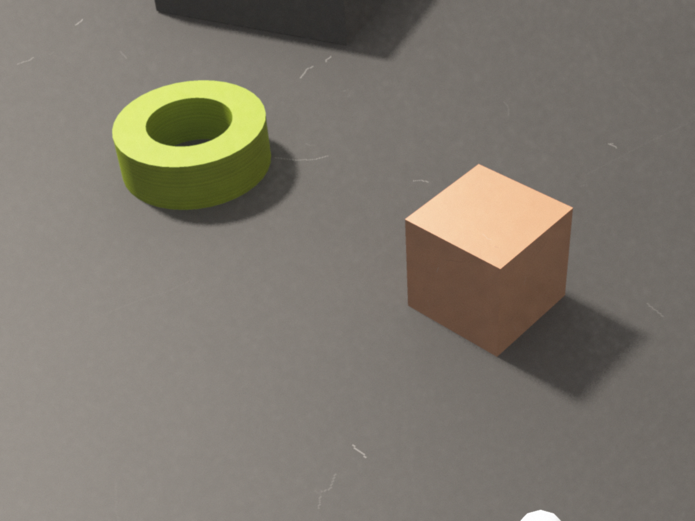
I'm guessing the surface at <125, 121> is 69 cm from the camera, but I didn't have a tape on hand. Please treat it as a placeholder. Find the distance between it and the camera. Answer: 41 cm
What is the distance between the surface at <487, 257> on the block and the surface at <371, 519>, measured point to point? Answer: 8 cm
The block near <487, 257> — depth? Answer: 31.6 cm
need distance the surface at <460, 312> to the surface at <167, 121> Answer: 15 cm
